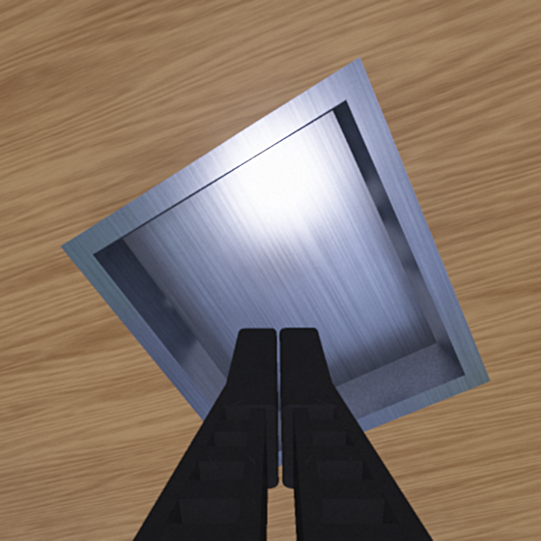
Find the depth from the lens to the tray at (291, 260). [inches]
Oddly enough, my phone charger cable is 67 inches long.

around 5.2 inches

